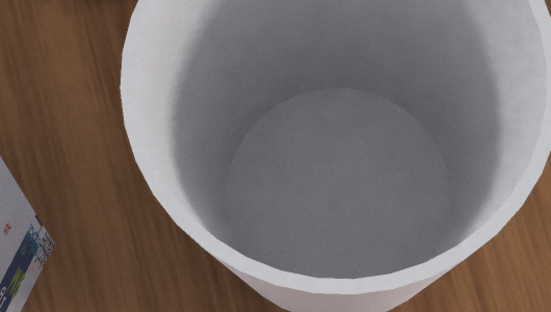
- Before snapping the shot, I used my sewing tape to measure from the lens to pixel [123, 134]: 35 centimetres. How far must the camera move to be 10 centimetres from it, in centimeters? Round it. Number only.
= 25
